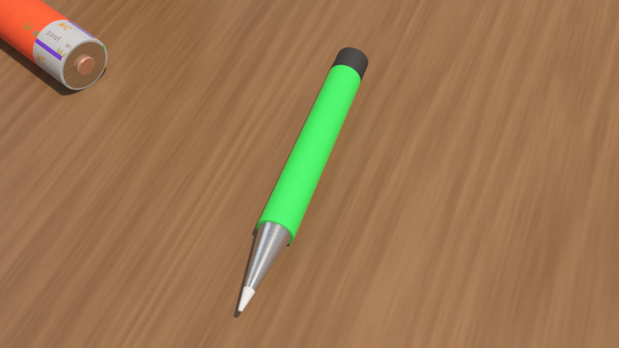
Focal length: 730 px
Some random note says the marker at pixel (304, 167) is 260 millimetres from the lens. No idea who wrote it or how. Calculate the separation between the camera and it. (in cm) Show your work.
Real size ≈ 1.2 cm
Endpoints: (281, 172), (315, 188)
Apparent size = sqrt((315 - 281)^2 + (188 - 172)^2) = 38 px
Depth = focal length * real size / apparent size = 730 * 1.2 / 38 = 23.1 cm
